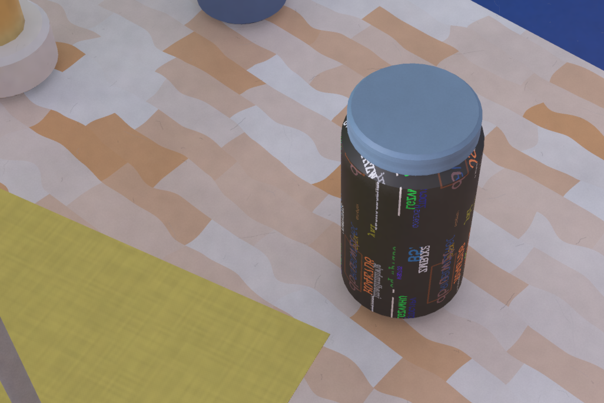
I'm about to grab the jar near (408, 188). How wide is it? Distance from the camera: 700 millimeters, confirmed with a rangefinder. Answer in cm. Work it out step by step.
Distance ≈ 70.0 cm, as given
Endpoints: (341, 191), (476, 191)
Span in pixels = 476 - 341 = 135 px
Focal length ≈ 1010 px
Real span = distance × span in pixels / focal length = 70.0 × 135 / 1010 = 9.4 cm
